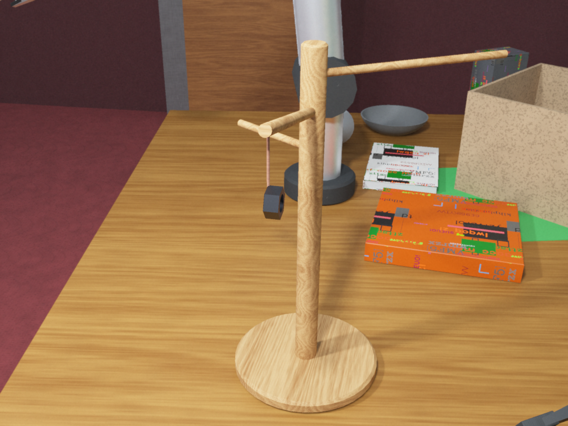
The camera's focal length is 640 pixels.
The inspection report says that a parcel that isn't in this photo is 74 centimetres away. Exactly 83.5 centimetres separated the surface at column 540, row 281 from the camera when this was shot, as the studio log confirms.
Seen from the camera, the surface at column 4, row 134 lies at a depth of 330.9 centimetres.
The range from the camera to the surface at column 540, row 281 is 83.5 centimetres.
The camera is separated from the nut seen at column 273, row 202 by 41.1 centimetres.
